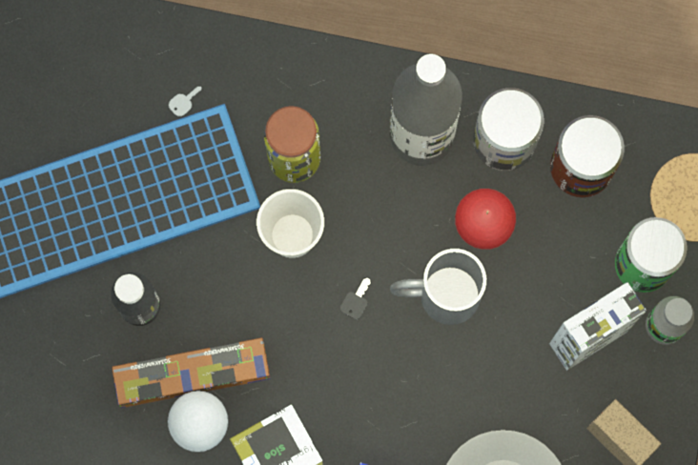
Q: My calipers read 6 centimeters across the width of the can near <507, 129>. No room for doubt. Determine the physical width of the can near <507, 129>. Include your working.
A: Actual size = 6.0 cm, as given
So the width is 6.0 cm.
